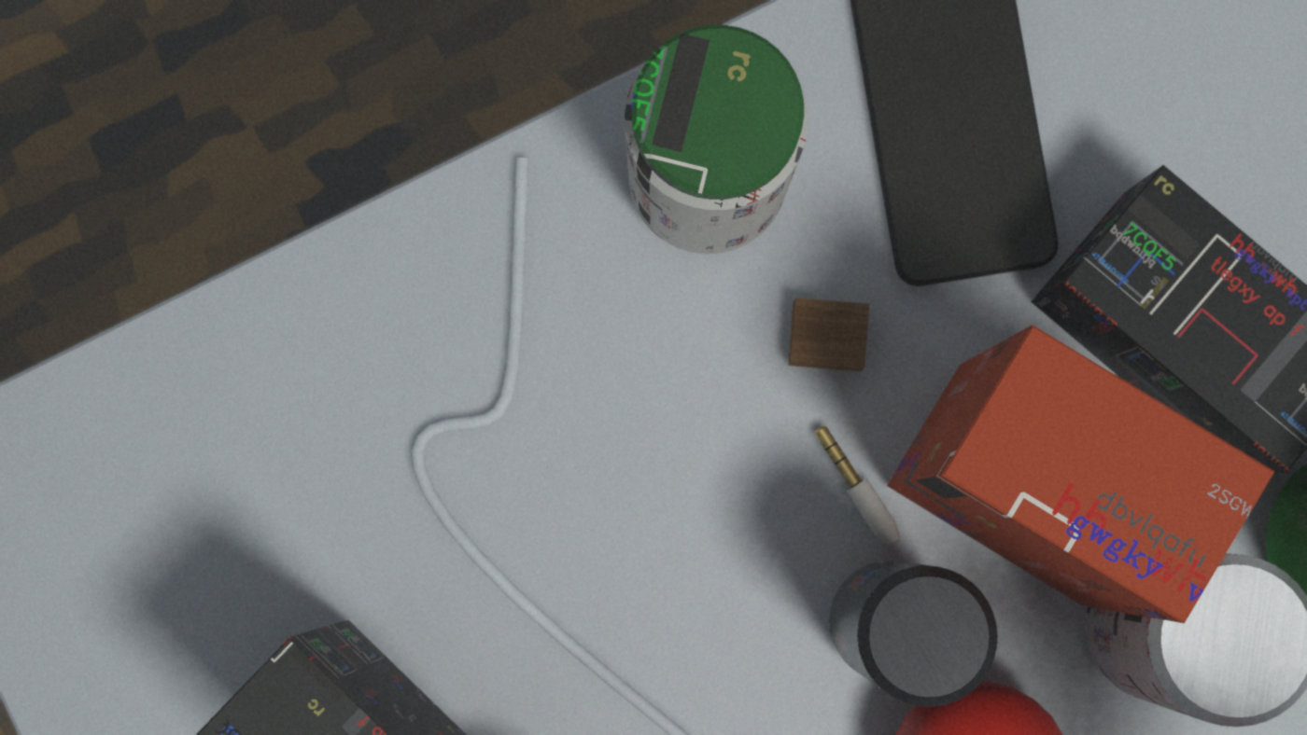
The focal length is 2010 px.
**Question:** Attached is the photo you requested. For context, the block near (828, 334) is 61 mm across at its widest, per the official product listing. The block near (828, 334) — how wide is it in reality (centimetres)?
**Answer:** 6.1cm wide.

